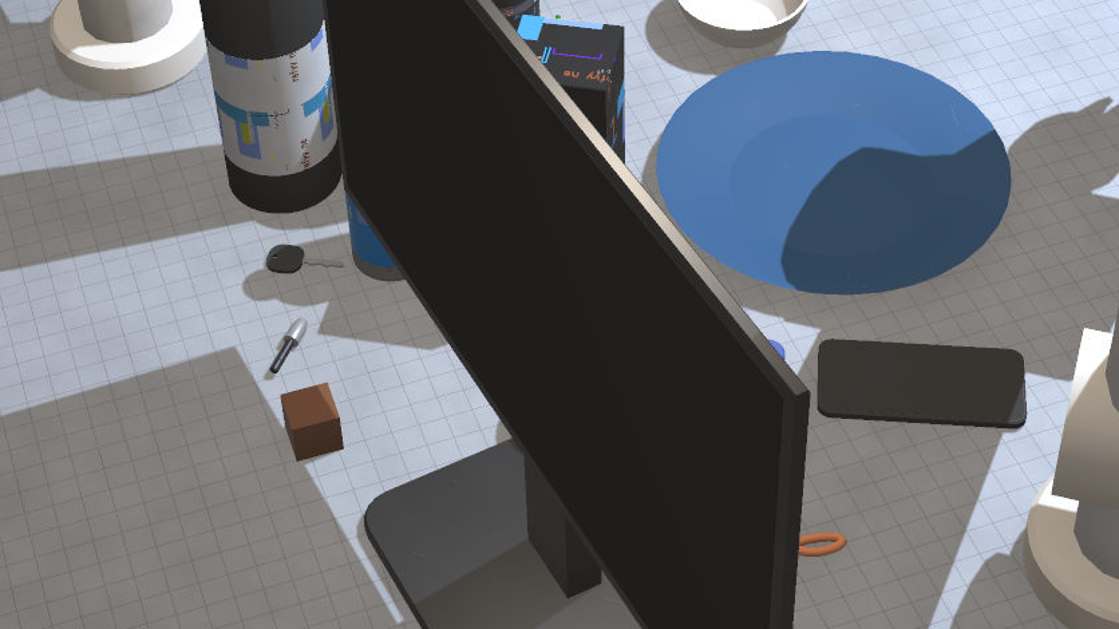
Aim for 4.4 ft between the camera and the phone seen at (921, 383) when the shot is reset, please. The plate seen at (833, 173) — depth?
Along the camera's viewing axis, the plate seen at (833, 173) is 6 ft out.
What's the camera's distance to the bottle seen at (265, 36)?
In camera coordinates, the bottle seen at (265, 36) has a depth of 5.6 ft.
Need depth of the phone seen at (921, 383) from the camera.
The camera is separated from the phone seen at (921, 383) by 5.4 ft.
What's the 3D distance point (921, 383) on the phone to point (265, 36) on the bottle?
The vector from point (921, 383) on the phone to point (265, 36) on the bottle has a length of 1.7 ft.
